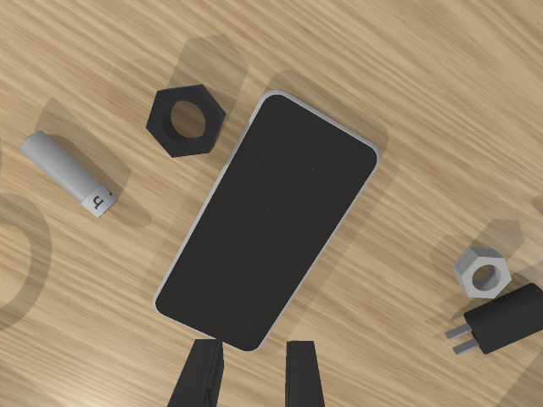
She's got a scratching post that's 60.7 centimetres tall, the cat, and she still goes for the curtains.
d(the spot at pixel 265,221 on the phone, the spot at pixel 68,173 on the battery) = 10.2 centimetres
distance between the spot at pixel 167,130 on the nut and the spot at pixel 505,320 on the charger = 21.5 centimetres
